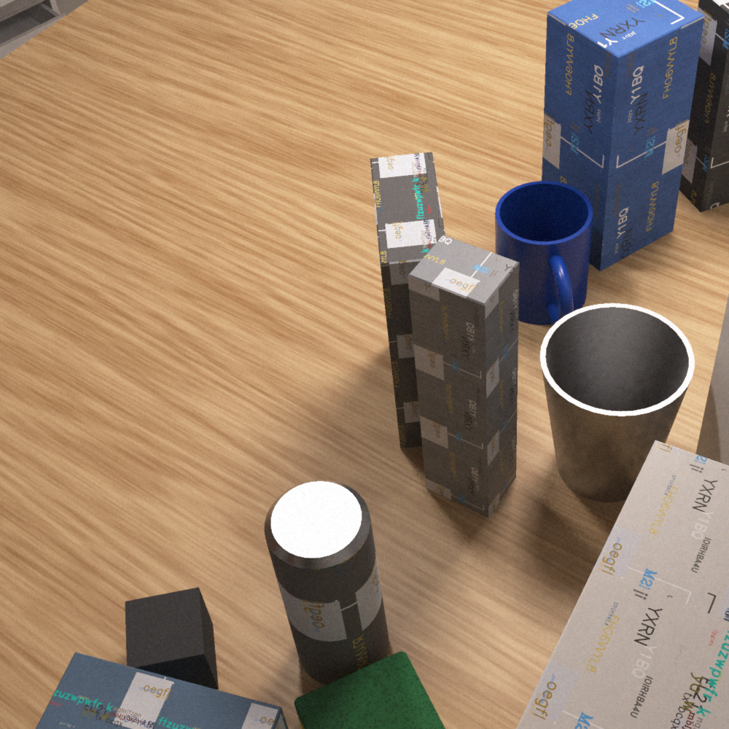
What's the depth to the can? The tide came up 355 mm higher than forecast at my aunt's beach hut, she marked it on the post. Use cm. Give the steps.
True size ≈ 5.1 cm
Endpoints: (280, 593), (377, 566)
Size in the image = √((377 − 280)² + (593 − 566)²) = 101 px
Focal length ≈ 1140 px
Depth = focal length × true size / size in the image = 1140 × 5.1 / 101 = 57.6 cm
